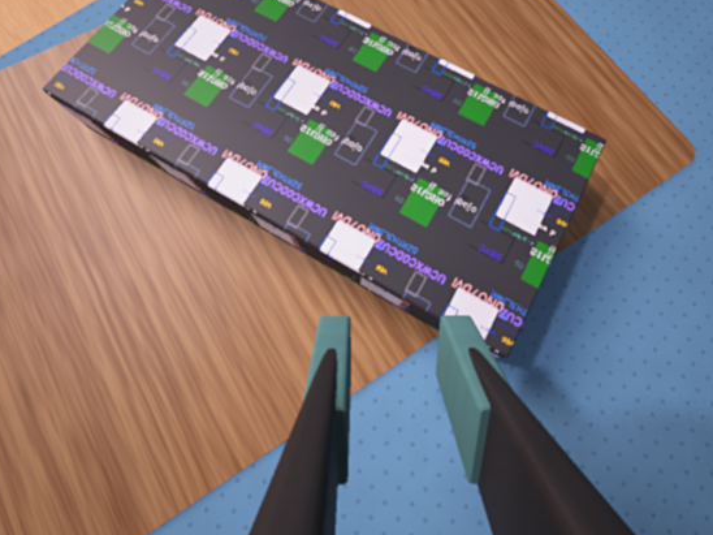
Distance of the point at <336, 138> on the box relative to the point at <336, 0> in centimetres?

Approximately 12.3 cm

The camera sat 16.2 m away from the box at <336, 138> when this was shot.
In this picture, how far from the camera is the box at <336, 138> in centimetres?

It looks closer to 16.2 cm, so I'd double-check that 16.2 m.

